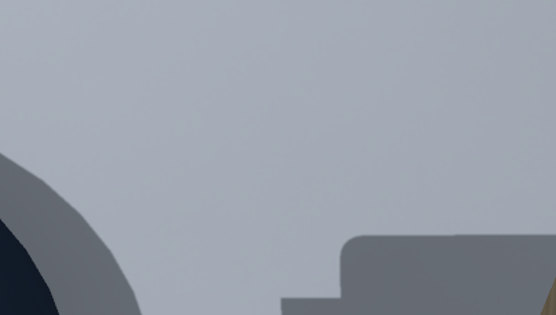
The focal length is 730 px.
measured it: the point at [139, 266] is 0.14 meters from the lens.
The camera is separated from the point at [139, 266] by 0.14 meters.
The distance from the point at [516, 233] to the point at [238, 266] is 0.051 meters.
